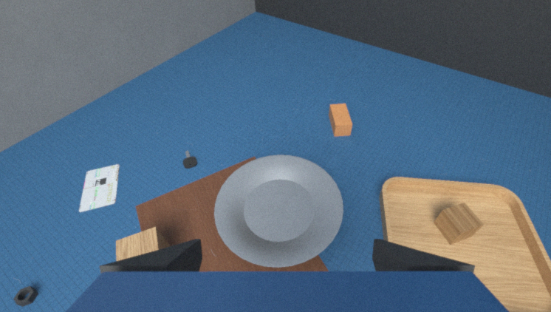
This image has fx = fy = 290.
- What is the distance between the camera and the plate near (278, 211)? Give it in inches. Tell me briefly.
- Close to 17.3 inches.
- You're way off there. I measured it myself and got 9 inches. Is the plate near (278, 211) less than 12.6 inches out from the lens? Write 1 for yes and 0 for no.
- 1
